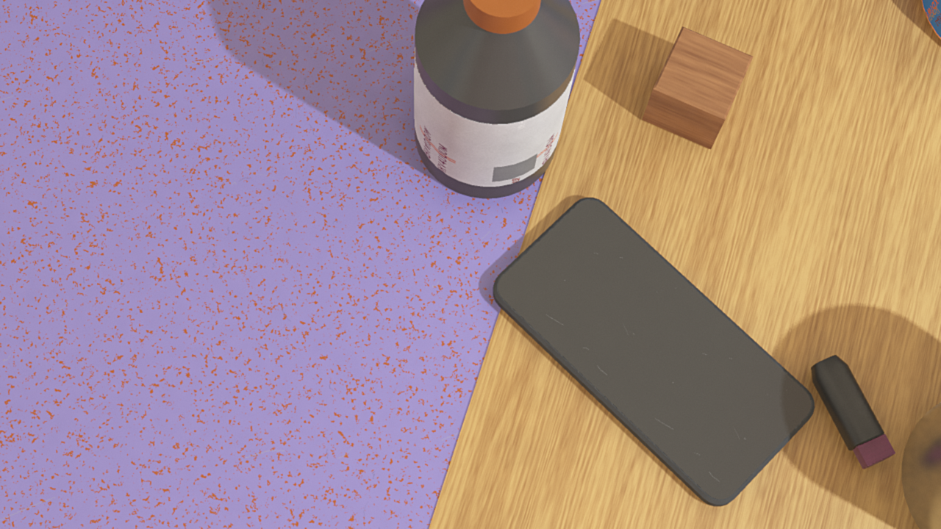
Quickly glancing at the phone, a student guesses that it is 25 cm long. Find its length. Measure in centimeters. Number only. 14.1
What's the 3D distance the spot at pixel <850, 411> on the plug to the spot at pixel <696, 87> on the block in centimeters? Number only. 15.8
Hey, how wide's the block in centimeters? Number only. 3.5
